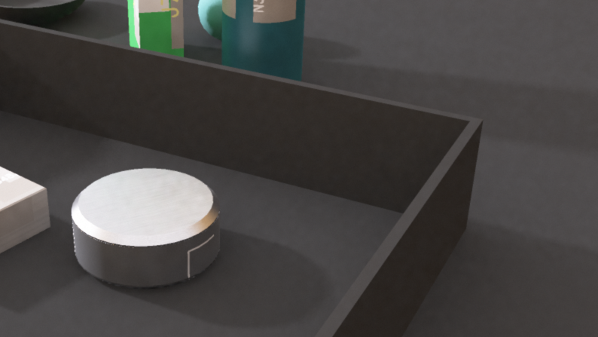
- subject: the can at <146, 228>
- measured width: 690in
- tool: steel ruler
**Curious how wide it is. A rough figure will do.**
Roughly 3in. The 690in figure must have the wrong number or unit.

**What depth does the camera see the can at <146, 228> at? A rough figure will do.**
approx. 20in

